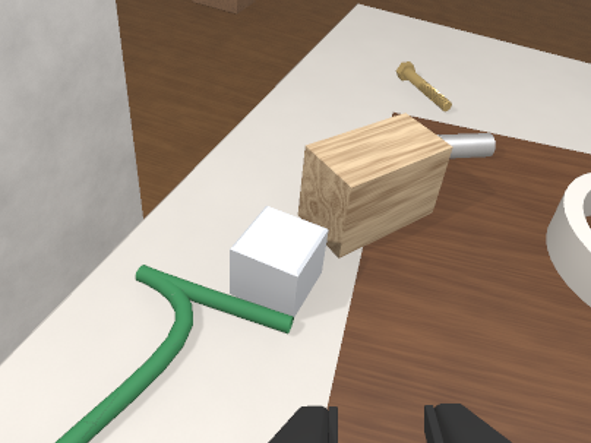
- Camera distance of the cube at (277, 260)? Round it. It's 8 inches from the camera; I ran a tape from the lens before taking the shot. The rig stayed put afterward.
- 8 inches
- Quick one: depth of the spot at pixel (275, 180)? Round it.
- 11 inches
